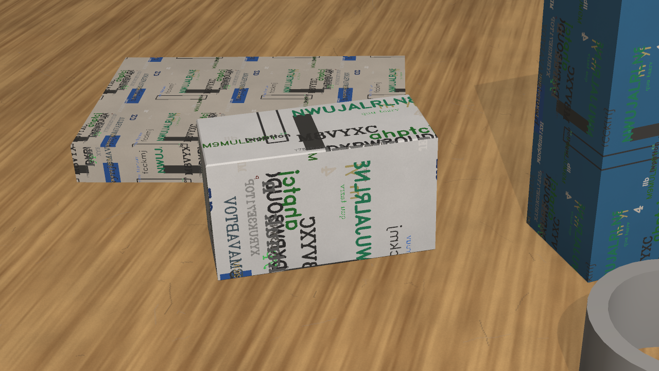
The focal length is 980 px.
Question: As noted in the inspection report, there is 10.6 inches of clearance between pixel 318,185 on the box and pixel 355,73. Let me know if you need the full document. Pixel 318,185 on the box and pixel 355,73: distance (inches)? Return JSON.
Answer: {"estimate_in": 10.6}

